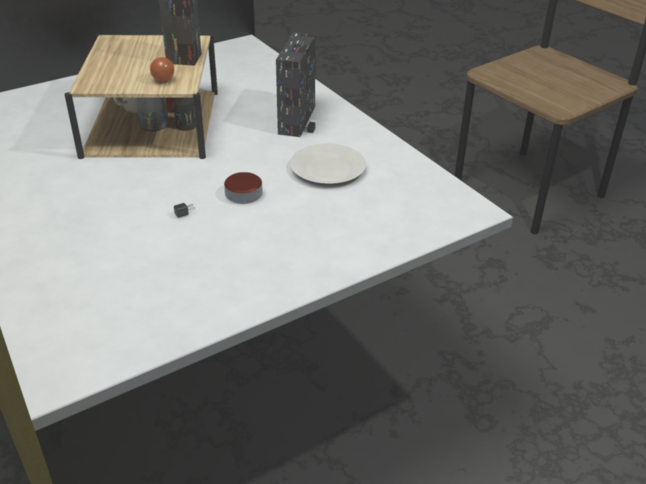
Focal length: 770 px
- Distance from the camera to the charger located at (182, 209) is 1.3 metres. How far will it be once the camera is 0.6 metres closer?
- 0.7 metres
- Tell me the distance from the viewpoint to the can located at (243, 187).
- 1.33 metres
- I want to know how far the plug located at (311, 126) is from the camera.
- 1.54 metres
